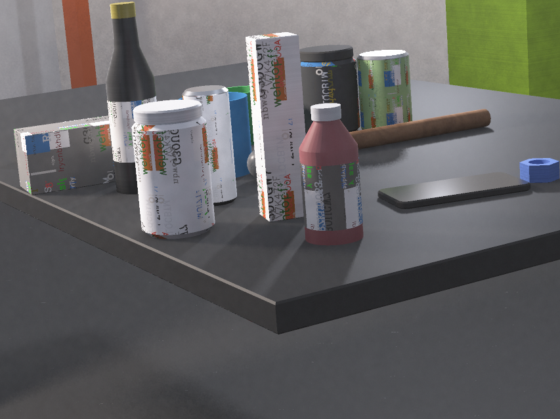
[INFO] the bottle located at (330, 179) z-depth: 1.3m
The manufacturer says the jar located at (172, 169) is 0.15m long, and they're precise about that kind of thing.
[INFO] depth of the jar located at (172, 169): 1.41m
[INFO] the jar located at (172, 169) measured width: 0.08m
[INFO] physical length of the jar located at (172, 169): 0.15m
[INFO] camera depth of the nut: 1.54m
